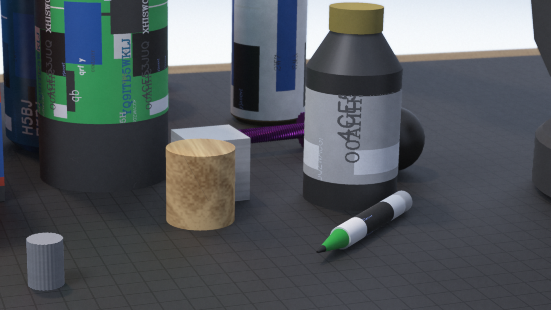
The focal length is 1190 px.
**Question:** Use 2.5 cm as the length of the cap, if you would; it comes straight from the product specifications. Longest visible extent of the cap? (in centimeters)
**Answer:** 2.5 cm.

